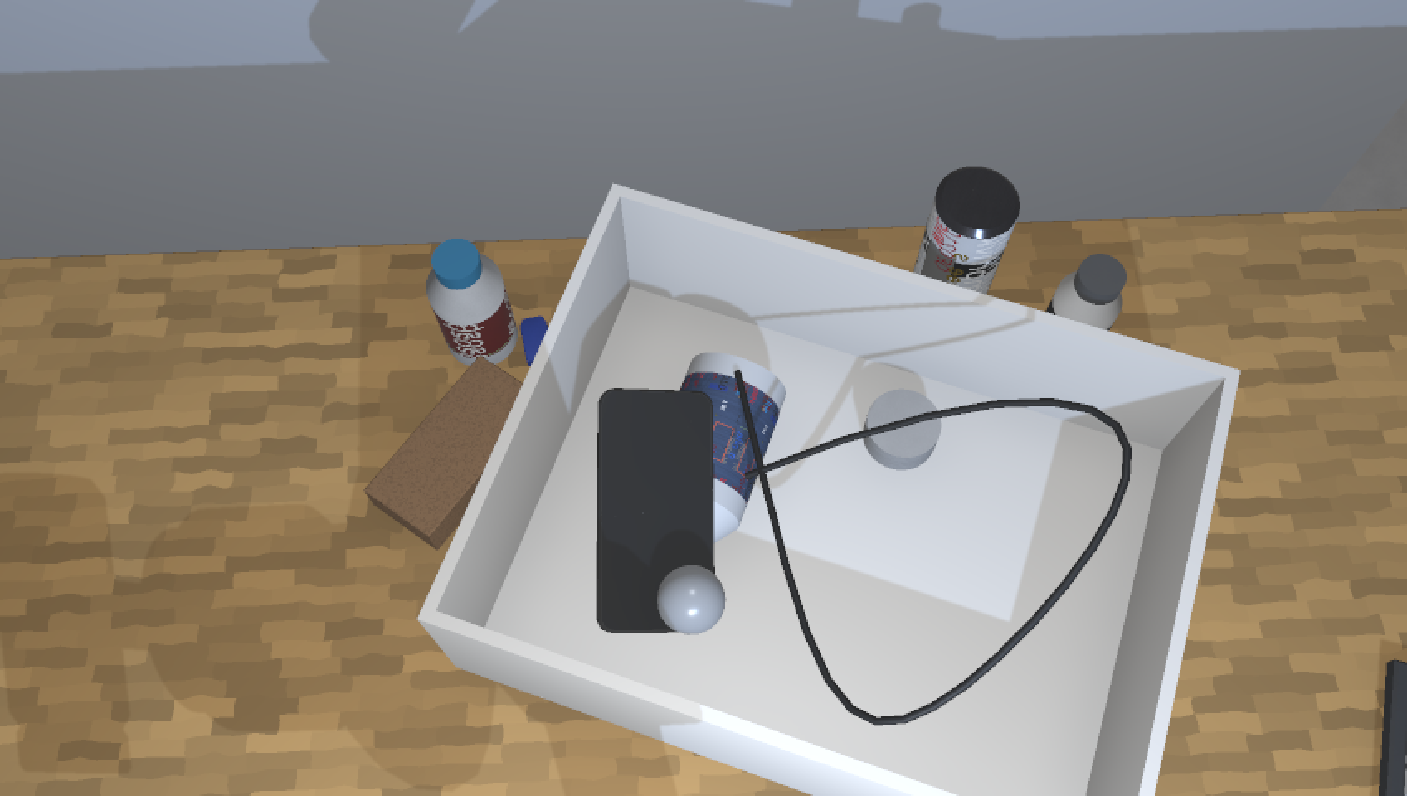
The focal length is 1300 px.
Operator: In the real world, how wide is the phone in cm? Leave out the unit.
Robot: 6.9
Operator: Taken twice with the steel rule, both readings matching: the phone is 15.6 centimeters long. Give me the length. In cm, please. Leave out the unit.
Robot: 15.6
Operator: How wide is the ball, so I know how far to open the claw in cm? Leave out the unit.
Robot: 4.1
